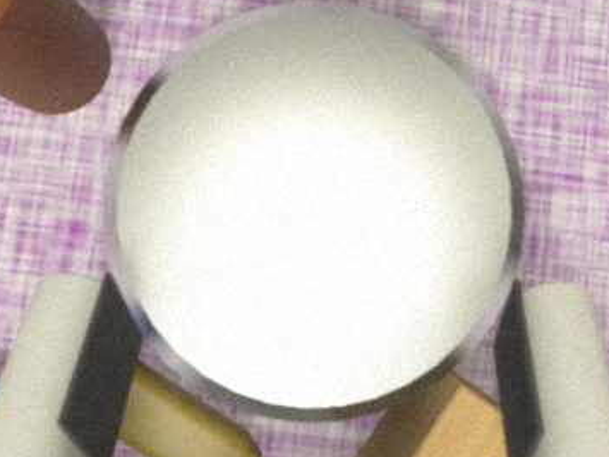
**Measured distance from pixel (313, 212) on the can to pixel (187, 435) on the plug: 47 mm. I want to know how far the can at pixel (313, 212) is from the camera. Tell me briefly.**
Depth: 102 mm.

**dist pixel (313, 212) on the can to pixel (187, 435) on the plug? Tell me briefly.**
47 mm

